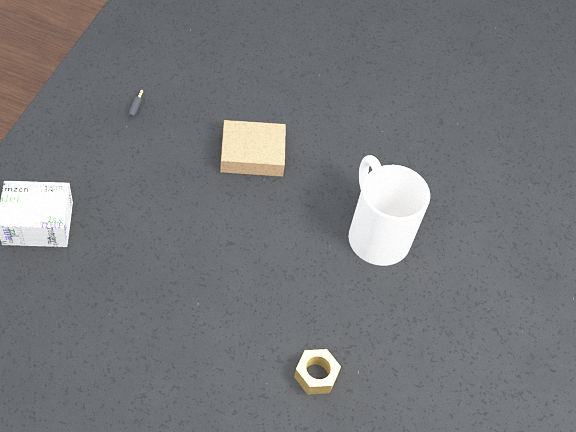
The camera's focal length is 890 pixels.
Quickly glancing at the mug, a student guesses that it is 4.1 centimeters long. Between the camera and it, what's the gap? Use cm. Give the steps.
Physical span ≈ 11.0 cm
Edges: (367, 261), (400, 166)
Span in the image = √((400 − 367)² + (261 − 166)²) = 101 px
Distance = focal length × physical span ÷ span in the image = 890 × 11.0 ÷ 101 = 96.9 cm
